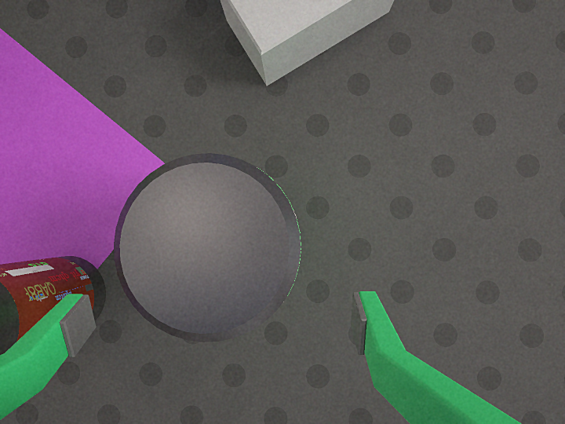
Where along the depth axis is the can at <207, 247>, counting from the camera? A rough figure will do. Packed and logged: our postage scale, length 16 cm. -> About 13 cm from the camera.
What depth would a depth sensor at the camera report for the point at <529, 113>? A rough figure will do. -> Estimated at 25 cm.
